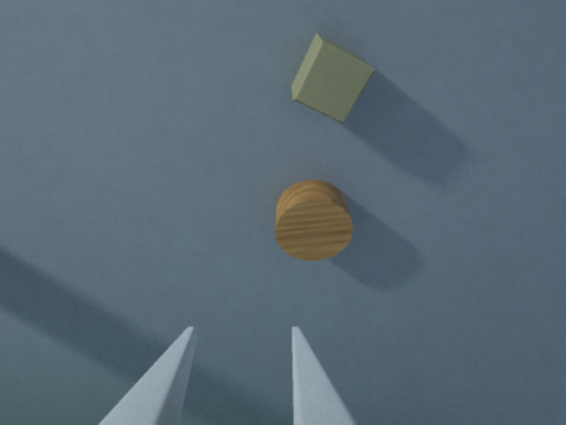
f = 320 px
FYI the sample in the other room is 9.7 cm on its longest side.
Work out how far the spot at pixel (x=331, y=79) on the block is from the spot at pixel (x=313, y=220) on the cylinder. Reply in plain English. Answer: 9 cm or so.
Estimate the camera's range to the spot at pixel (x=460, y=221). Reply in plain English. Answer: It's about 26 cm away.
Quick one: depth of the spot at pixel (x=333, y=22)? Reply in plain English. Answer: Roughly 18 cm.
